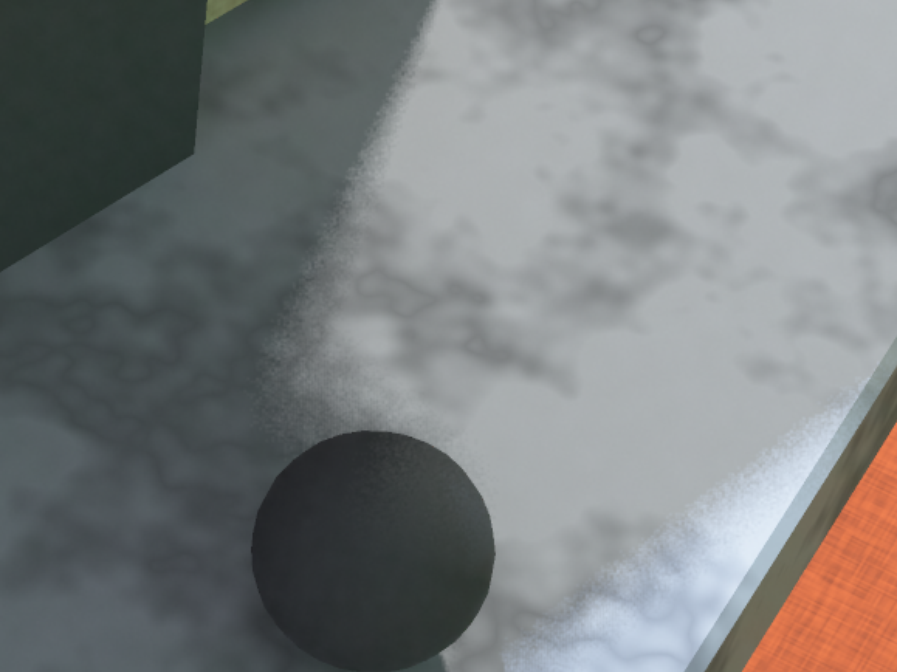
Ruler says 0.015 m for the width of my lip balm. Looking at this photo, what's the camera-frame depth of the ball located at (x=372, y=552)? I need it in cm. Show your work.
True span: about 3.0 cm
Opposite edges: (273, 617), (473, 484)
Span in pixels = sqrt((473 - 273)^2 + (617 - 484)^2) = 240 px
Focal length: about 3840 px
Distance from the camera = focal length * true span / span in pixels = 3840 * 3.0 / 240 = 48.0 cm
